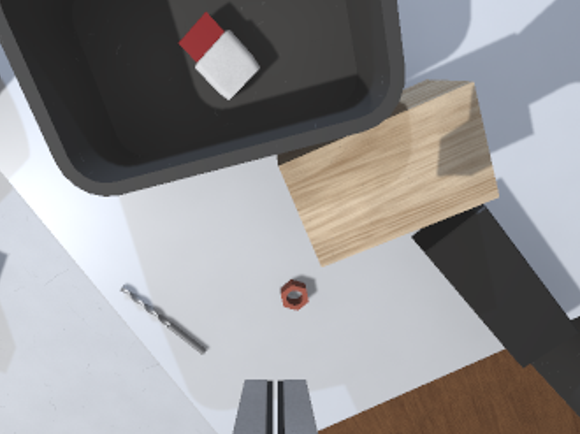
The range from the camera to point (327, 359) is 28.6 cm.
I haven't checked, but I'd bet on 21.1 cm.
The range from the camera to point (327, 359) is 28.6 cm.
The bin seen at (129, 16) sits 21.4 cm from the camera.
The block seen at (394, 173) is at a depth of 19.2 cm.
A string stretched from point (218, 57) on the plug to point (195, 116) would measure 3.6 cm.
